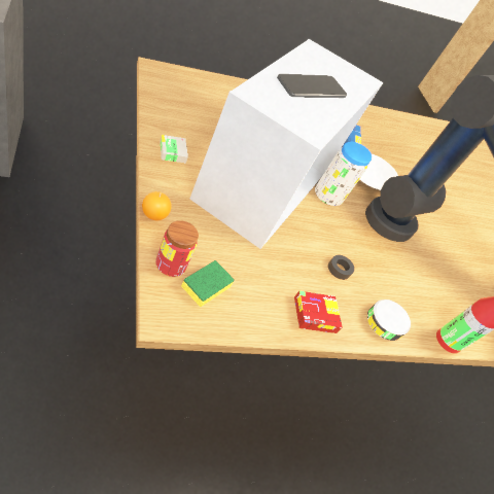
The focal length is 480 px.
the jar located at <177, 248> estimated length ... 114 millimetres
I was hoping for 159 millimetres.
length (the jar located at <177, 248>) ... 114 millimetres
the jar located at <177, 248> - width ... 60 millimetres
